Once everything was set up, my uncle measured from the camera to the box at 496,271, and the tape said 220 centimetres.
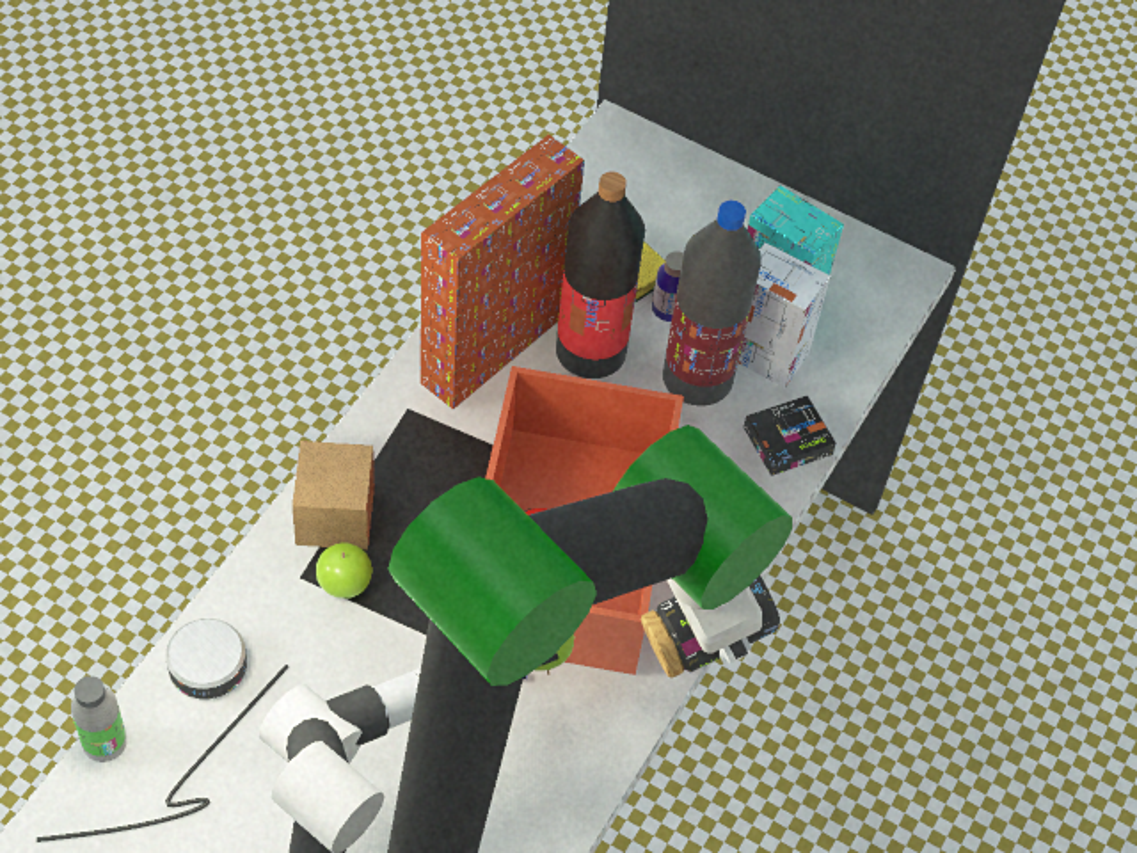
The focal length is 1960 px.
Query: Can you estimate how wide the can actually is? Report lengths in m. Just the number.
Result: 0.08
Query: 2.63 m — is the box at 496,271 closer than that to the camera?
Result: yes
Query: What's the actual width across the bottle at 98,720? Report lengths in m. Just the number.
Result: 0.05
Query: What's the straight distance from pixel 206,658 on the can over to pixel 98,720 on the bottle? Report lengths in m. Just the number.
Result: 0.15
